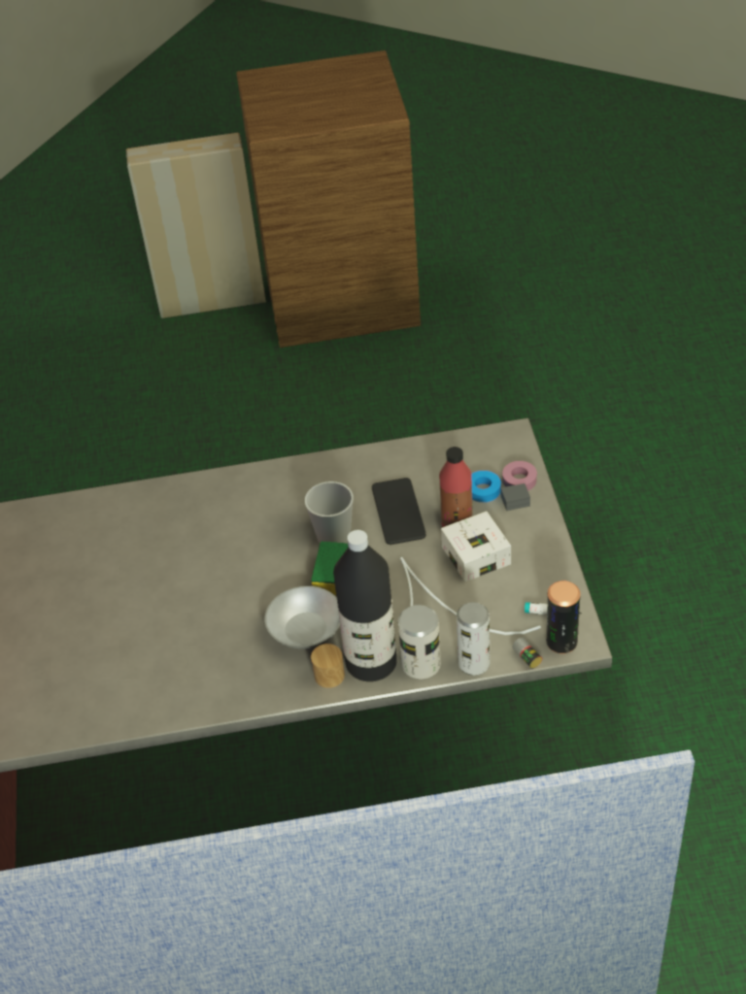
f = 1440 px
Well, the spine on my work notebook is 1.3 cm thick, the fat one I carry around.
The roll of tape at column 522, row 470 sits 272 cm from the camera.
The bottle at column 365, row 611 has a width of 9 cm.
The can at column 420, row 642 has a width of 6 cm.
